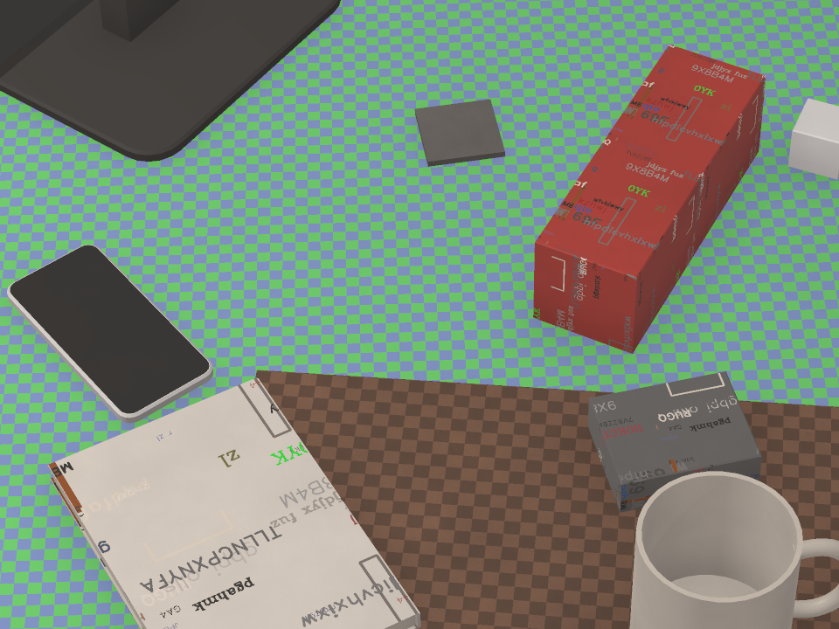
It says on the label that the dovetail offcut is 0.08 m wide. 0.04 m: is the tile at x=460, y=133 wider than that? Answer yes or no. yes
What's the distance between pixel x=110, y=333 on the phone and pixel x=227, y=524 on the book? 0.18 m
